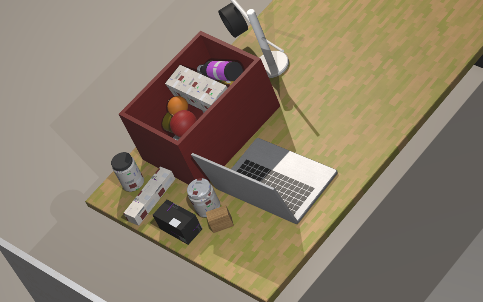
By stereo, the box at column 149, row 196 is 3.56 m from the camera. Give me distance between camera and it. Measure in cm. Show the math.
Distance ≈ 356.0 cm, as given
No estimate is needed, so the answer is 356.0 cm.
